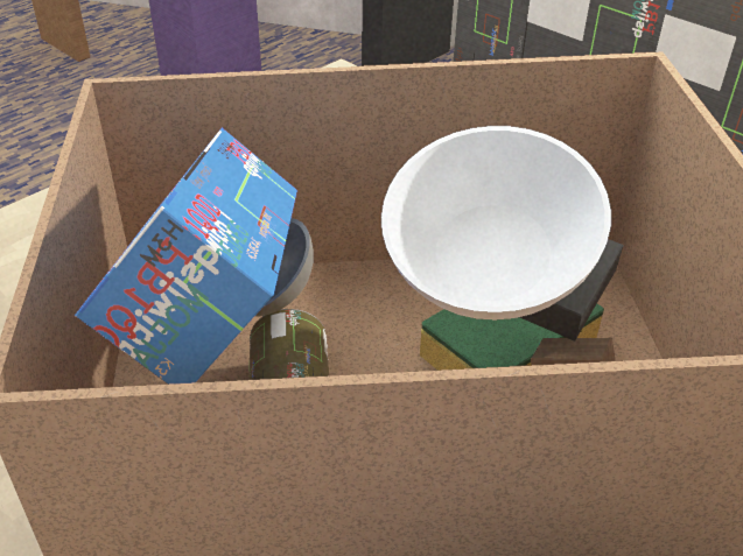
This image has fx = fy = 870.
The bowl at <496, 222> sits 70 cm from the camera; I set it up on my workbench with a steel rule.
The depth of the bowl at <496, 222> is 70 cm.
